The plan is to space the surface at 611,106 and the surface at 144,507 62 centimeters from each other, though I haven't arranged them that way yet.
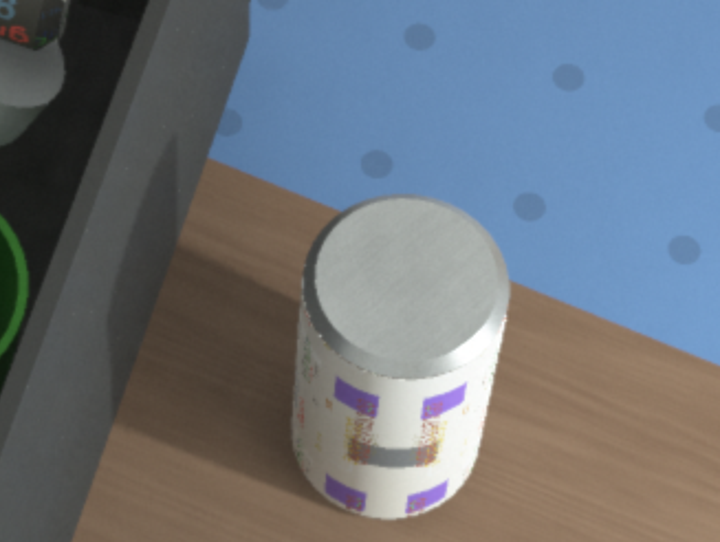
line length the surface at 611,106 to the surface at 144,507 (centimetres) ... 24
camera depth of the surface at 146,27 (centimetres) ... 89.8
